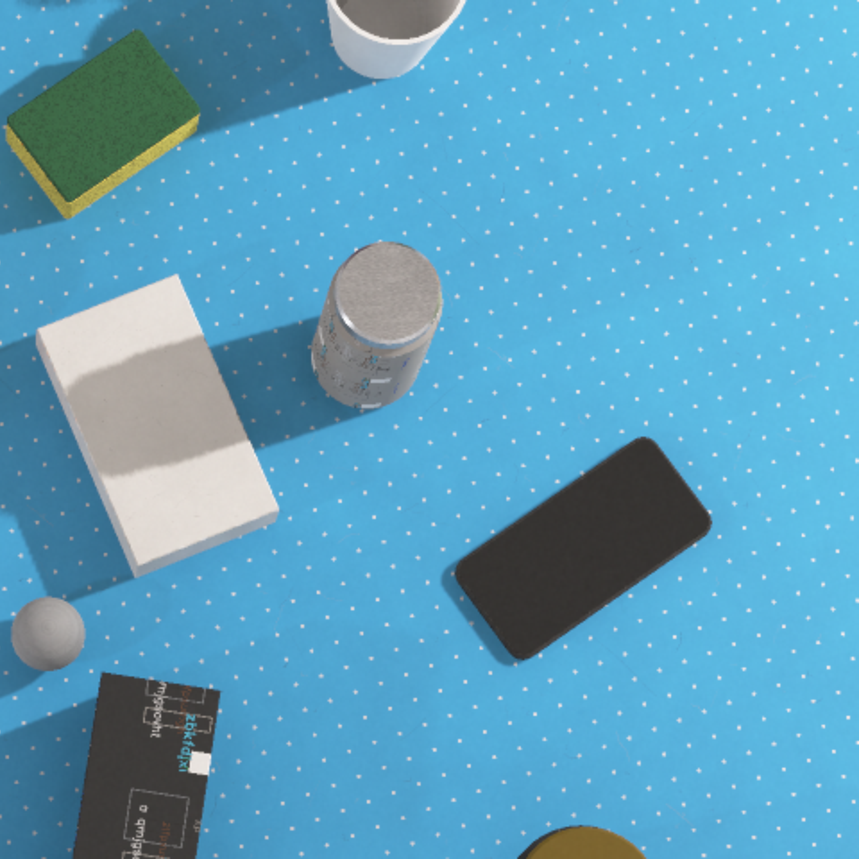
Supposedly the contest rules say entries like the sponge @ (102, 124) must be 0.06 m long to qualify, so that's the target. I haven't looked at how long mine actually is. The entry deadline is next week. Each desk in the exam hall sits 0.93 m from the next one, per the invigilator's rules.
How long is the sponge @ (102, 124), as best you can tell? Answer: 0.1 m.
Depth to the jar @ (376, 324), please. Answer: Estimated at 2.46 m.
